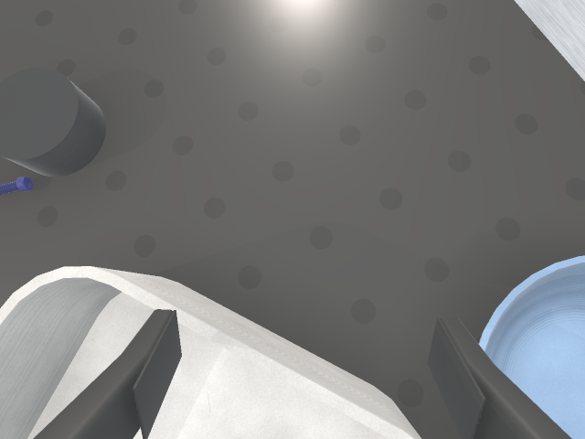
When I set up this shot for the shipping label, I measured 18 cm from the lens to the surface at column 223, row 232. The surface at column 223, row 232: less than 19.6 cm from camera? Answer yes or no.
yes

